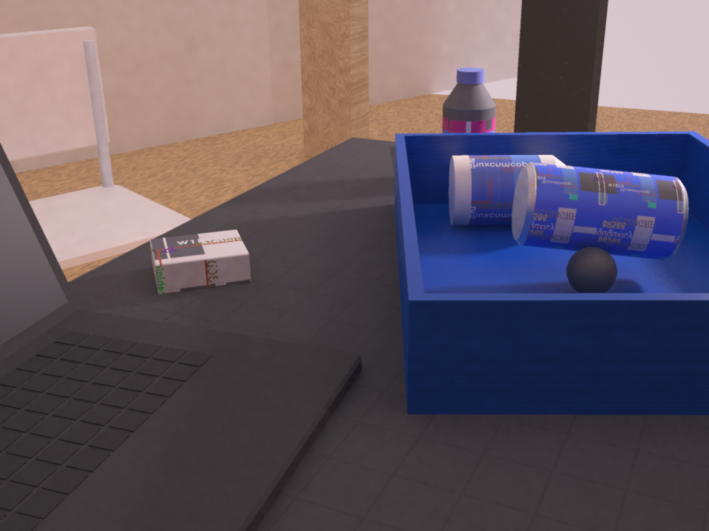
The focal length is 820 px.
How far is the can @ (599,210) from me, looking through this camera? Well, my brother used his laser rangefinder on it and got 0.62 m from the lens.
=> 0.62 m
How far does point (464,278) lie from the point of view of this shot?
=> 0.672 m
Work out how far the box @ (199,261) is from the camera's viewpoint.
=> 0.656 m
